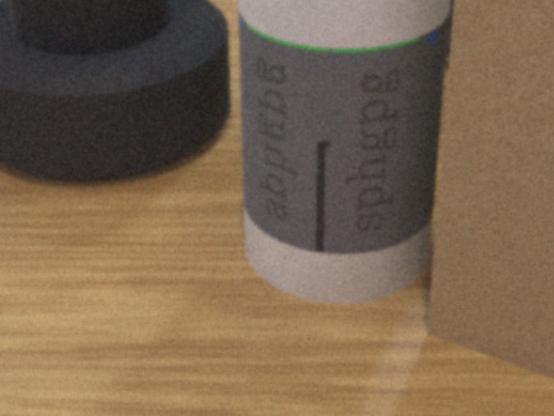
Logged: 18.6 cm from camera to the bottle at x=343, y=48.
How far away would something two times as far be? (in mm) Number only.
372

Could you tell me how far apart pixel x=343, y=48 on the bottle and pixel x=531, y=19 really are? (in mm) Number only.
34

